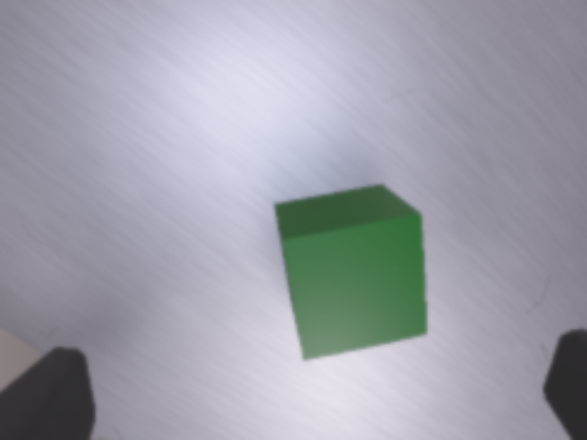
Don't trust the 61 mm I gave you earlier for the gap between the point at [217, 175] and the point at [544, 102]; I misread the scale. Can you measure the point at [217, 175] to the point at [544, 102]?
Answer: About 83 mm
